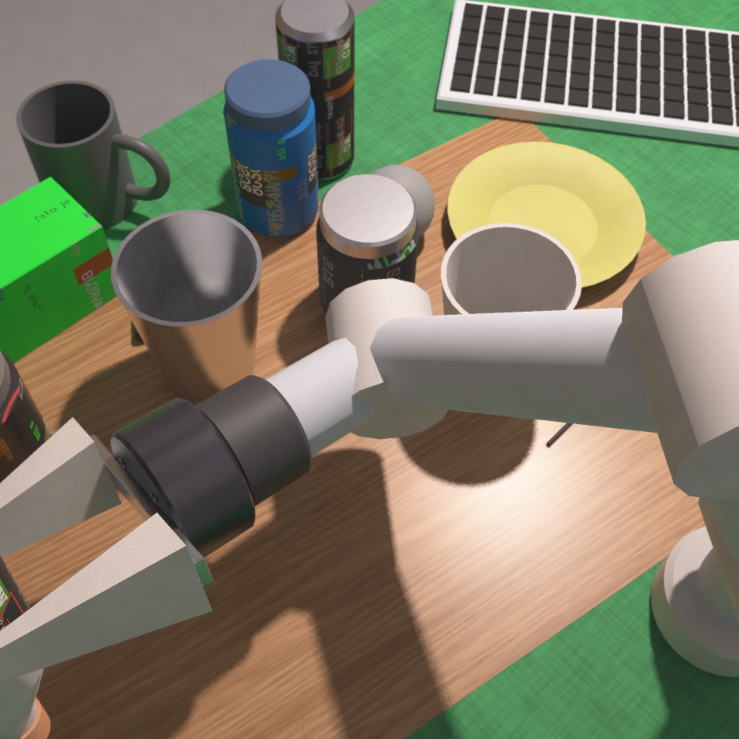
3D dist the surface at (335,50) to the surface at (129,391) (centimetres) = 26.4
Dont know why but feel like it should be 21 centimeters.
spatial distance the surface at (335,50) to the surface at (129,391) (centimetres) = 26.4
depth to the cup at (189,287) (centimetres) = 62
